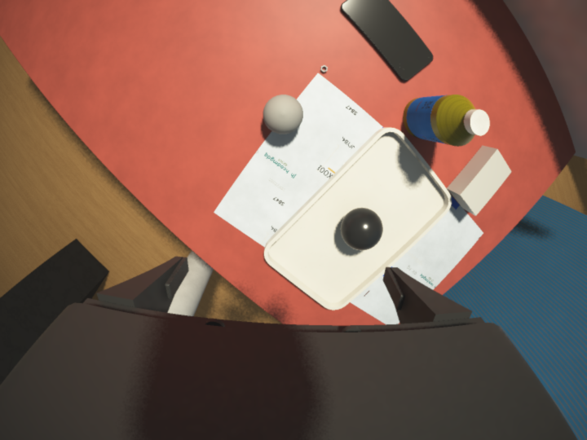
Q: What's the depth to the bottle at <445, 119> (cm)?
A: 30cm or so.
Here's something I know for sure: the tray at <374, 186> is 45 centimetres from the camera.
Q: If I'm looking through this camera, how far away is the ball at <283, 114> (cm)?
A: 35.8cm.
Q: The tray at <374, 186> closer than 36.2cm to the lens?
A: no
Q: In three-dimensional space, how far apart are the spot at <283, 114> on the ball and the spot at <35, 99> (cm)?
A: It comes to 167.8cm.
